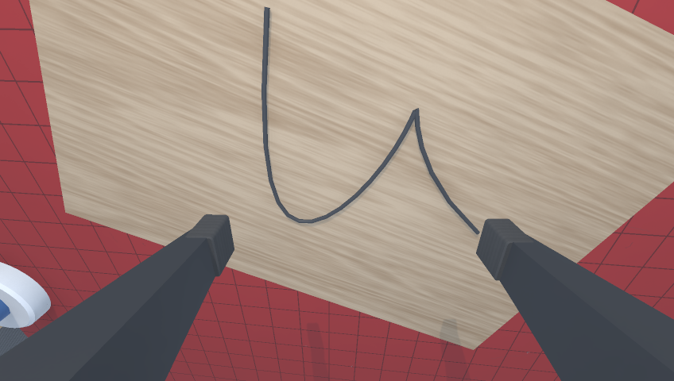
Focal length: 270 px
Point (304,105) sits 0.178 meters from the camera.
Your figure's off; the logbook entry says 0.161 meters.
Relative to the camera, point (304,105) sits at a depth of 0.161 meters.
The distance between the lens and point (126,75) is 0.162 meters.
